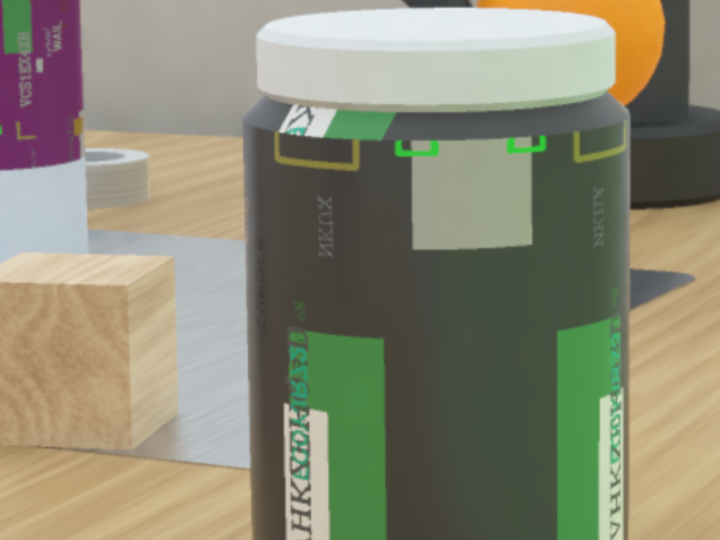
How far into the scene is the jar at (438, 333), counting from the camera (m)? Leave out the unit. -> 0.6
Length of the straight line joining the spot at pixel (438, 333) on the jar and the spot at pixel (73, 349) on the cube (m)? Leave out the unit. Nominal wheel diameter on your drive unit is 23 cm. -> 0.233
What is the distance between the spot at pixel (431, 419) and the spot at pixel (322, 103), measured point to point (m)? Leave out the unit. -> 0.07
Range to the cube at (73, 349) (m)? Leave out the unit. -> 0.812
